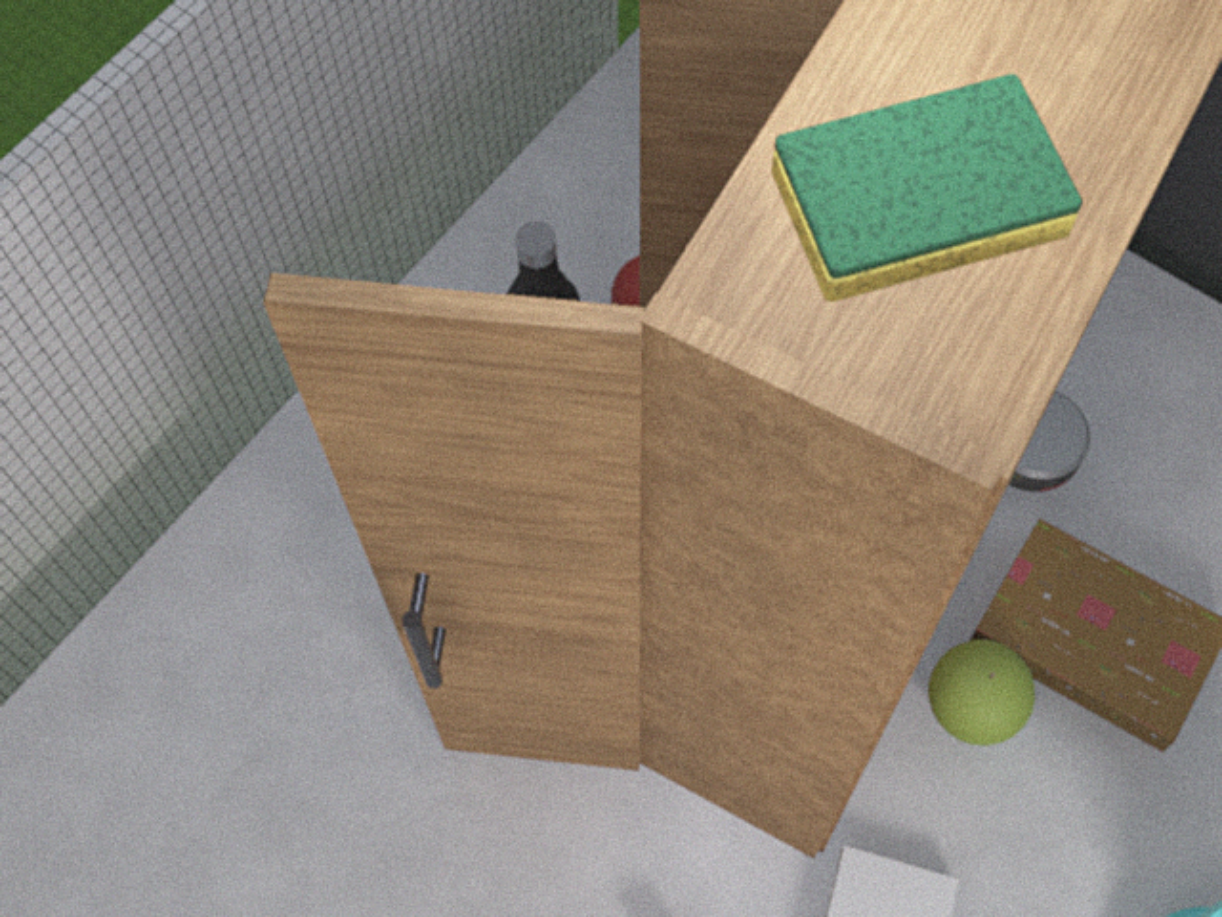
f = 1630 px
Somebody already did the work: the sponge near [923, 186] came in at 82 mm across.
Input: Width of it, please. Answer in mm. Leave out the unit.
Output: 82
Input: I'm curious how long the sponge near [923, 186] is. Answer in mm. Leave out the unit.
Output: 124
